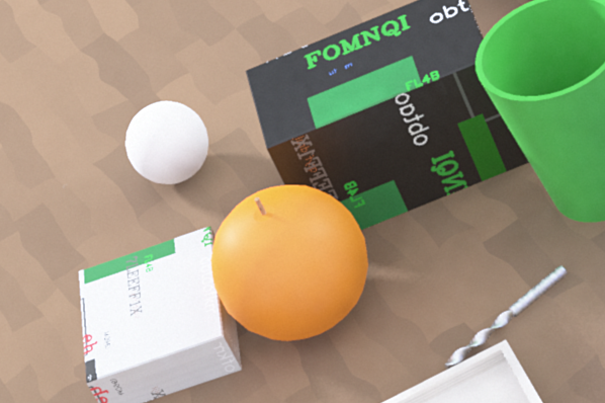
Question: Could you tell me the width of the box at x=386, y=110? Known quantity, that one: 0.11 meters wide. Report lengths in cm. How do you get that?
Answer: Actual span = 11.0 cm (as stated)
No estimate is needed, so the answer is 11.0 cm.
